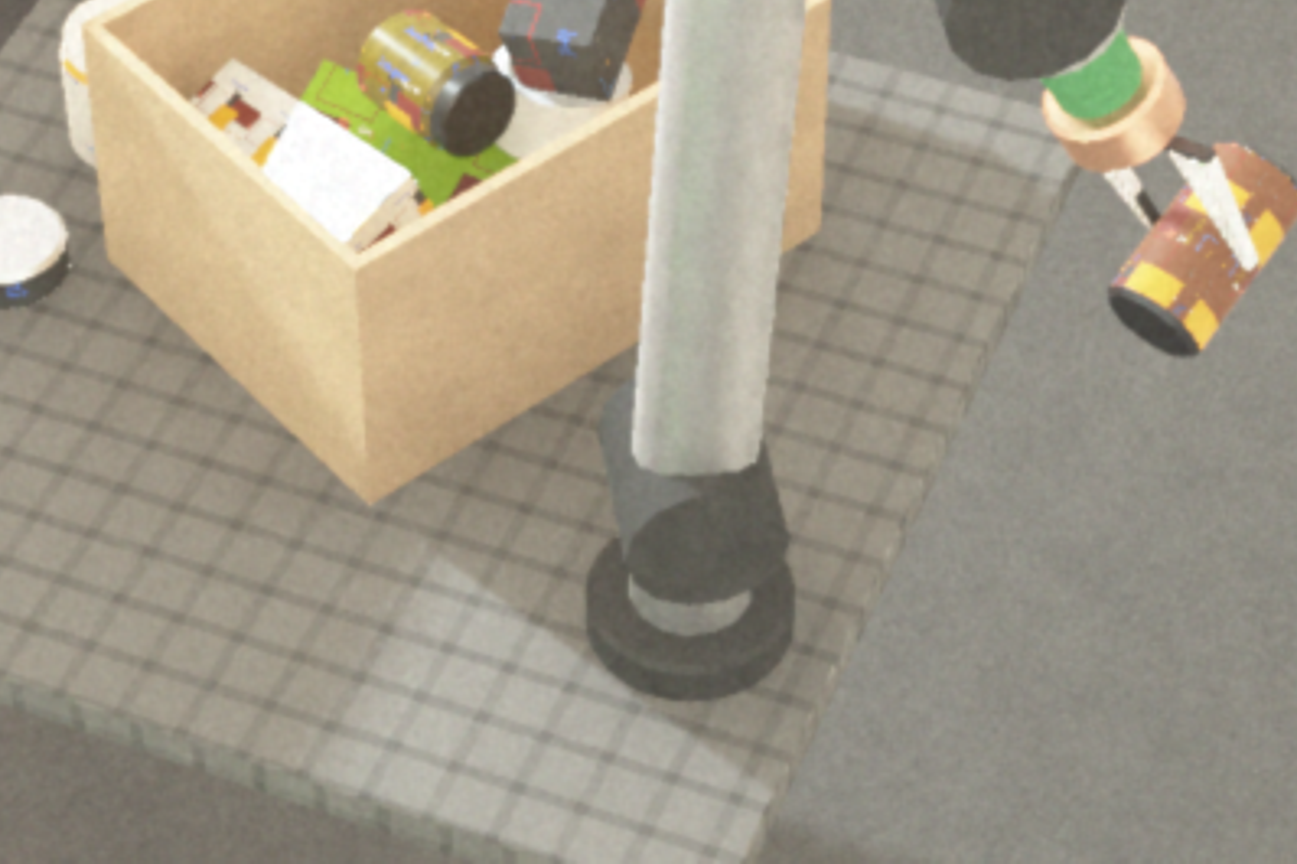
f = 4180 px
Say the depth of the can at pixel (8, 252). 2.9 m.
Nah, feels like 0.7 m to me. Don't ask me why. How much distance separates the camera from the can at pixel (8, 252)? 2.9 m.
